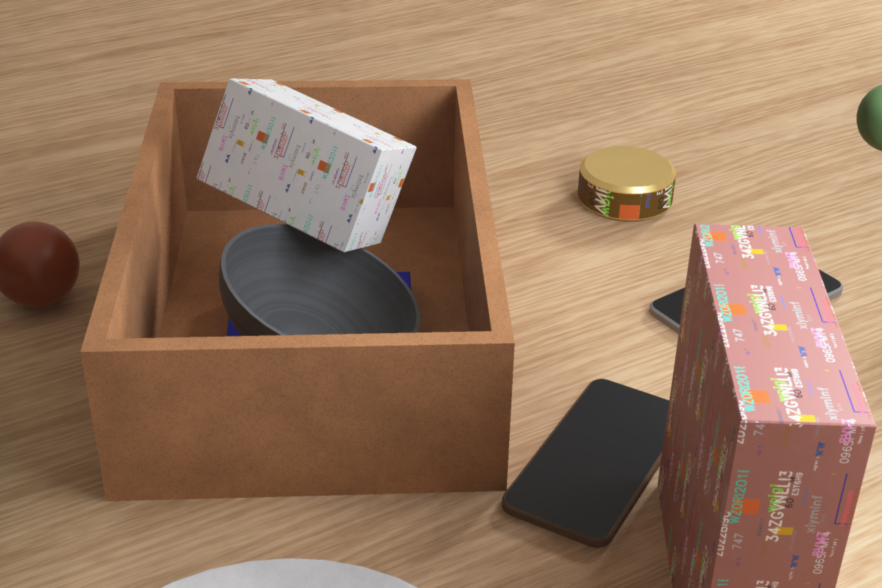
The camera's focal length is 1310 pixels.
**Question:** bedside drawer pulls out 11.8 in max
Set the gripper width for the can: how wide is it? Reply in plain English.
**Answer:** The width of the can is 3.3 in.

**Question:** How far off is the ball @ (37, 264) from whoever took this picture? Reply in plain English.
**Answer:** The z-distance from the camera to the ball @ (37, 264) is 39 in.

